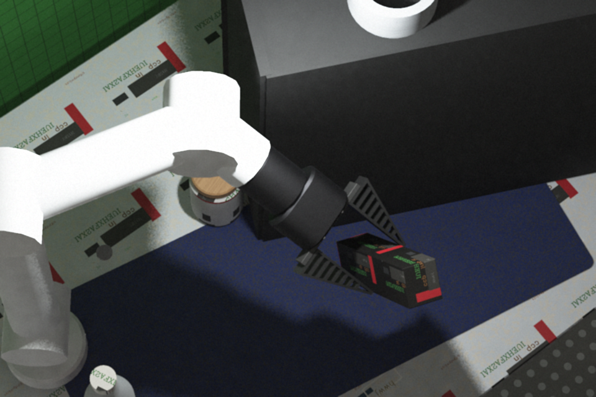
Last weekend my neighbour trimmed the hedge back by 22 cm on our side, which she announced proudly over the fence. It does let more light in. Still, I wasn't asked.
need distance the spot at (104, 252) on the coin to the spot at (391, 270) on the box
55 cm

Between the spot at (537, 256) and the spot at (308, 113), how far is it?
50 cm

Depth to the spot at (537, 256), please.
225 cm

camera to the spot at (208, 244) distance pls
224 cm

